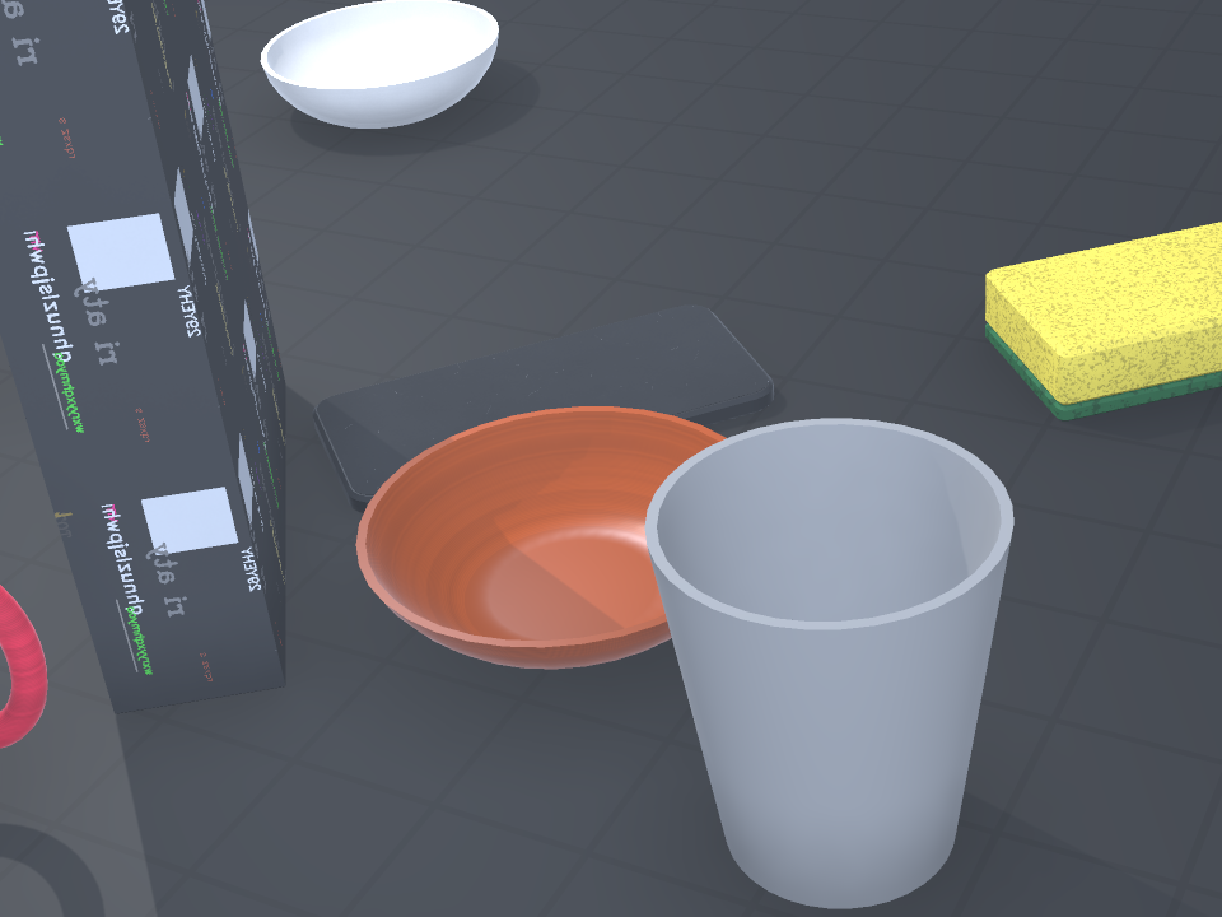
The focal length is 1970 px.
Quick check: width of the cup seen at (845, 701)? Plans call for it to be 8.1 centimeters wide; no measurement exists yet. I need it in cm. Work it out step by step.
Depth ~ 47.9 cm
Opposite edges: (670, 630), (981, 689)
Span in pixels = sqrt((981 - 670)**2 + (689 - 630)**2) = 317 px
True span = depth * span in pixels / focal length = 47.9 * 317 / 1970 = 7.7 cm
